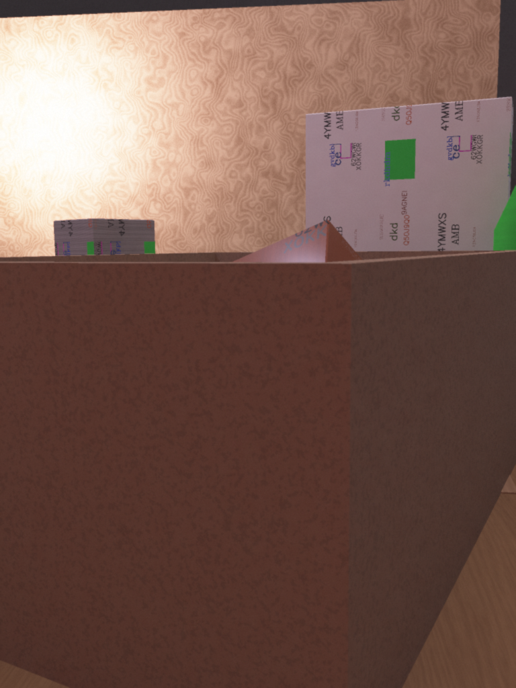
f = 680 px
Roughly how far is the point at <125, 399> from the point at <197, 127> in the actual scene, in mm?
931 millimeters
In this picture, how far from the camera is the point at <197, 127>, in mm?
1094 millimeters
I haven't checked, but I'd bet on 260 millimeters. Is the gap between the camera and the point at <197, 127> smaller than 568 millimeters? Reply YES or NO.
NO
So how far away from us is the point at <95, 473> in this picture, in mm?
252 millimeters
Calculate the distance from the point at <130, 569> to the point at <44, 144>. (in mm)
1012 millimeters
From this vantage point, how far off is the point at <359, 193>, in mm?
680 millimeters
